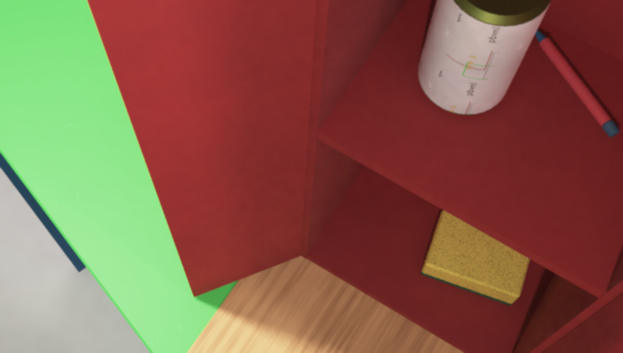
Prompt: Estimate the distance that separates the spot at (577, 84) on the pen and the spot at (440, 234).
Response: 26.3 cm.

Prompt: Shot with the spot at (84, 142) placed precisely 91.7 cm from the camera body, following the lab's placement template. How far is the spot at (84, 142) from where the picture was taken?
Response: 91.7 cm.

